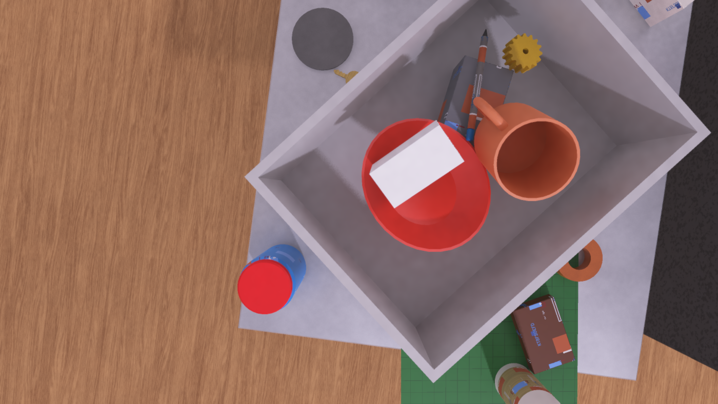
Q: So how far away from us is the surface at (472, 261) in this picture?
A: 0.709 metres
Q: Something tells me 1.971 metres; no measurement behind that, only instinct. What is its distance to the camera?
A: 0.709 metres
